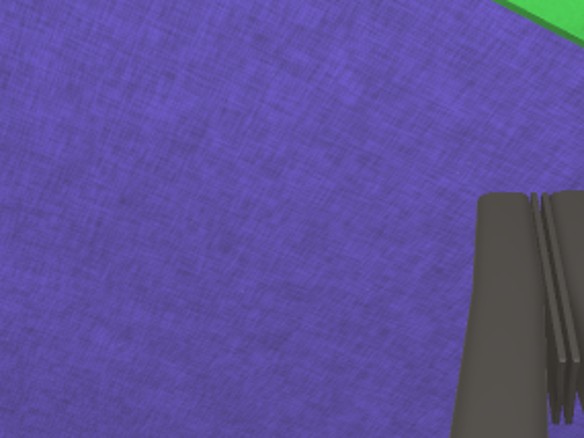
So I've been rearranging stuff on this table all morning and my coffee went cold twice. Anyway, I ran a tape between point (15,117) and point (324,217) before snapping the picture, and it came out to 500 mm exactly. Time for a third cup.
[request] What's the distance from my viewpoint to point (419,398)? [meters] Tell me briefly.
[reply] Along the camera's viewing axis, point (419,398) is 1.69 m out.
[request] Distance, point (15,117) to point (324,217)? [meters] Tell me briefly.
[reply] Going straight from point (15,117) to point (324,217) covers 0.5 m.
